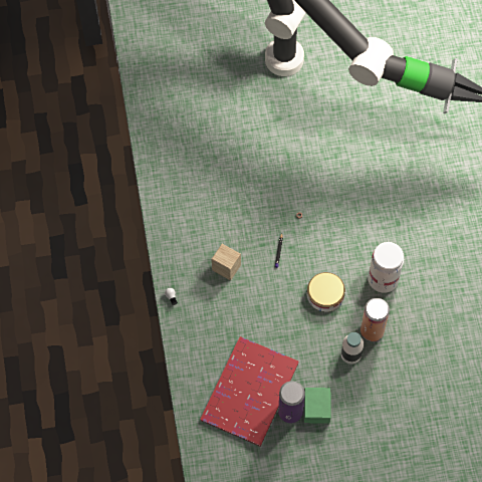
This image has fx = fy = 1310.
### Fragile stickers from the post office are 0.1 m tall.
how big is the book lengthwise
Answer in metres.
Probably 0.21 m.

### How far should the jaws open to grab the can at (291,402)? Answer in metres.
About 0.05 m.

